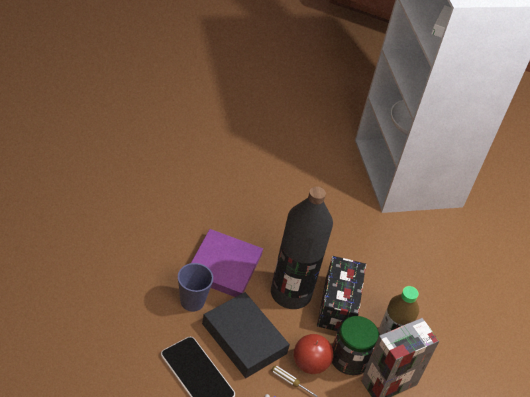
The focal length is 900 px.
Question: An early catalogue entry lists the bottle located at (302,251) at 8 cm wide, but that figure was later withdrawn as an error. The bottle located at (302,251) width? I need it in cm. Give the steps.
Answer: Depth ~ 173.2 cm
Opposite edges: (281, 241), (324, 253)
Apparent size = sqrt((324 - 281)**2 + (253 - 241)**2) = 45 px
Actual size = depth * apparent size / focal length = 173.2 * 45 / 900 = 8.7 cm
